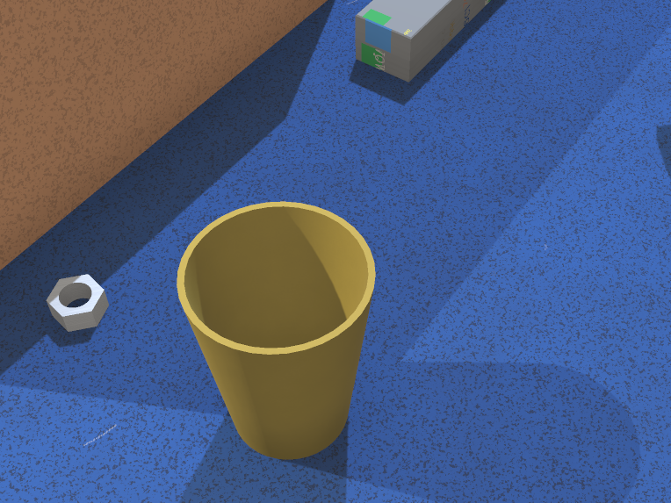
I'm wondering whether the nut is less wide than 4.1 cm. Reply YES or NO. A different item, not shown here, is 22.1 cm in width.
YES.
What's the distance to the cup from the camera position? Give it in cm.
47.9 cm.
